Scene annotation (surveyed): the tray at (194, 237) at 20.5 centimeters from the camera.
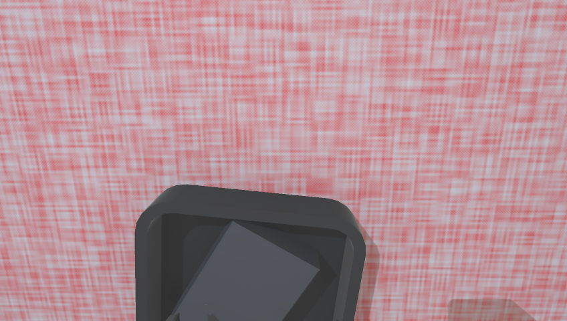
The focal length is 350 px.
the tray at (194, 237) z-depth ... 20.5 centimeters.
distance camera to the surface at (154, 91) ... 18.6 centimeters.
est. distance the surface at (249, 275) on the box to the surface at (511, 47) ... 17.6 centimeters.
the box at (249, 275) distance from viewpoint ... 18.5 centimeters.
